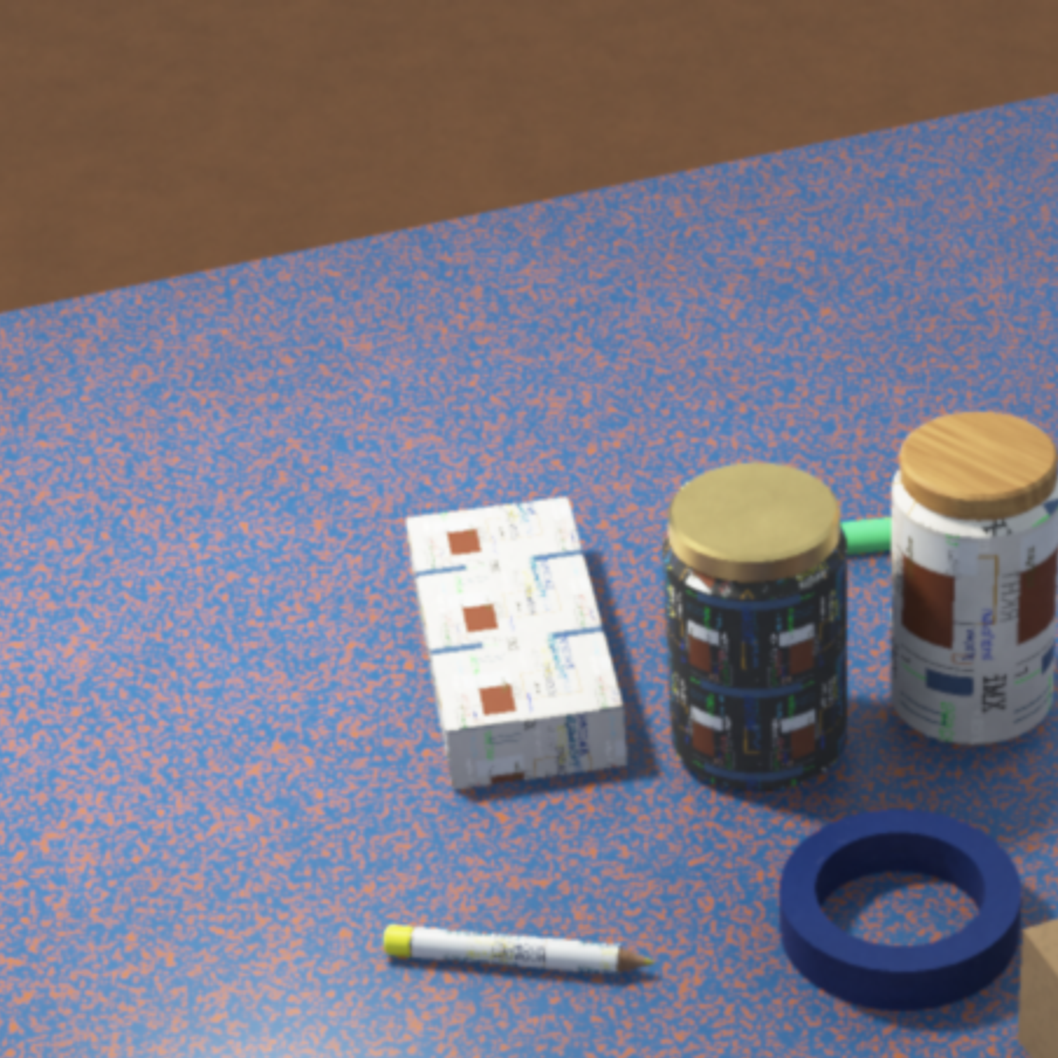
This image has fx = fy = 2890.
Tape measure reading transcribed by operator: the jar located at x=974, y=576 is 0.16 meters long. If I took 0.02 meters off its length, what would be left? 0.14 meters.
